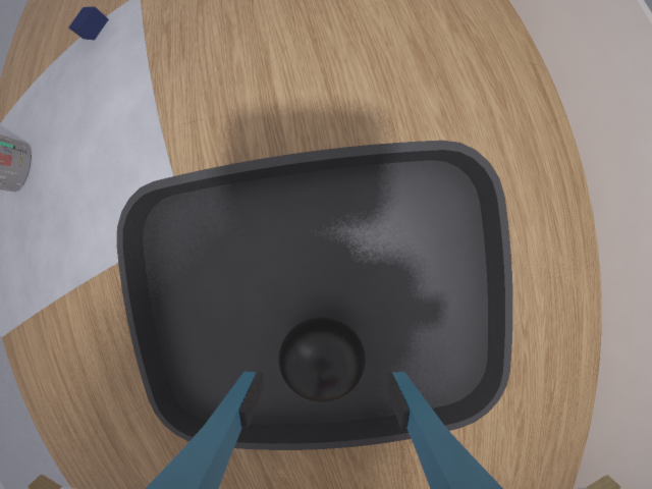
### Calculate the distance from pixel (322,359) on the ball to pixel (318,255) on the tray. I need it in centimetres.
7.8 centimeters

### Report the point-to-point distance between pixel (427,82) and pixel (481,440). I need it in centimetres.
32.9 centimeters

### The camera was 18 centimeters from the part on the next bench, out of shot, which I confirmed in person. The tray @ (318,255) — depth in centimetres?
21.2 centimeters

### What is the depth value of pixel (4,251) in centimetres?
23.2 centimeters

